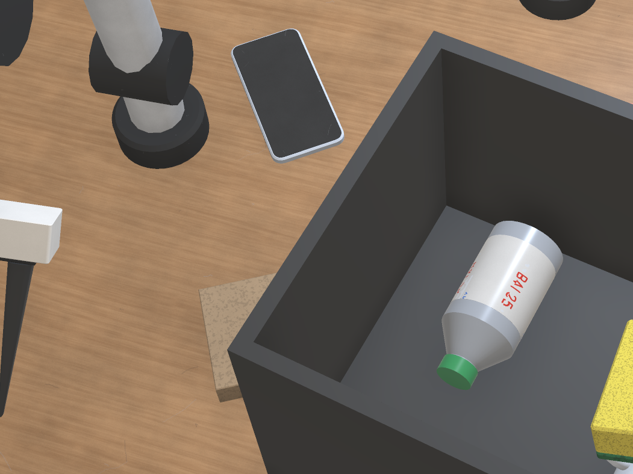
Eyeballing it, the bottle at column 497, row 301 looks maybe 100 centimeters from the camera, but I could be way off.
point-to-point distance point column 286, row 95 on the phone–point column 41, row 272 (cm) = 27.5
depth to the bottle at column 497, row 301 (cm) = 112
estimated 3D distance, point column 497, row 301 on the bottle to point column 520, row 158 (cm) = 11.4
